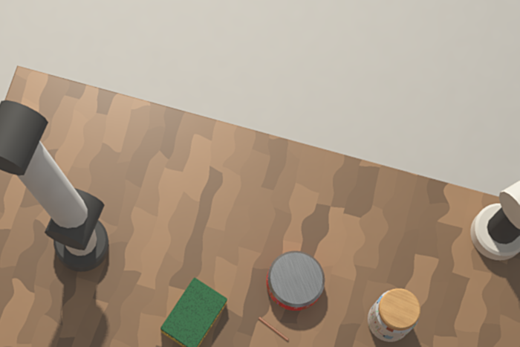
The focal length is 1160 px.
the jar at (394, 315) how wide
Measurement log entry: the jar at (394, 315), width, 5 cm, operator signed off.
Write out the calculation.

Real size = 5.0 cm (from the question)
Answer: 5.0 cm
